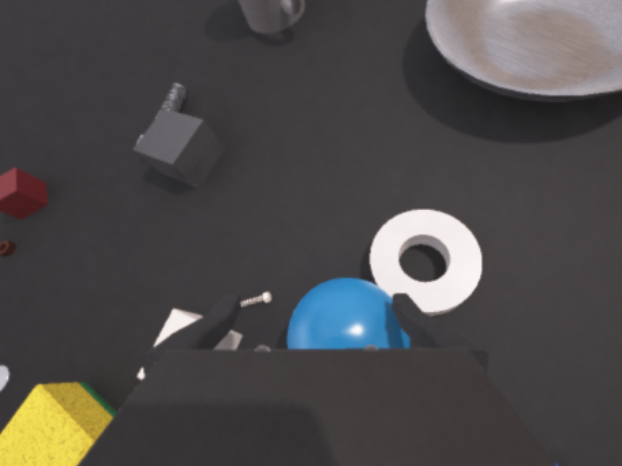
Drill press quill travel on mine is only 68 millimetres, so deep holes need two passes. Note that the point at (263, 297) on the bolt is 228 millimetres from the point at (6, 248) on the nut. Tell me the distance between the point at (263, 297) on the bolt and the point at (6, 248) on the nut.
The stated value is 228 millimetres.
